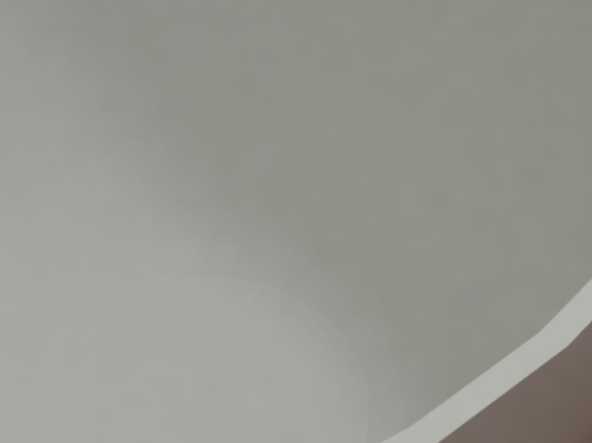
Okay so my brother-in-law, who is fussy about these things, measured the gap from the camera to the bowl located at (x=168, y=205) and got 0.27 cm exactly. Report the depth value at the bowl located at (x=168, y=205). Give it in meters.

I think there's been a mix-up: it looks like 0.269m, not 0.27 cm.

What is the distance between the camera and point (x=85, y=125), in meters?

0.274m

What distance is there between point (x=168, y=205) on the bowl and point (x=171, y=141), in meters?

0.011m

